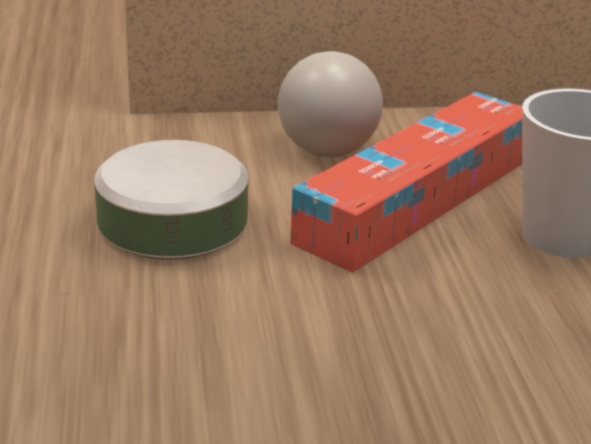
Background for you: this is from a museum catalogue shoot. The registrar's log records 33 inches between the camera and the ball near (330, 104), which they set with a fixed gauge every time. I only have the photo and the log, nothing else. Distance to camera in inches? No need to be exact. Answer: 33 inches
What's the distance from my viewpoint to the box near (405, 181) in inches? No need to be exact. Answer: 30 inches
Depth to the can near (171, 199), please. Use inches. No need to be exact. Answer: 29 inches
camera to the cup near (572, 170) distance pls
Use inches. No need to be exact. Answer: 29 inches
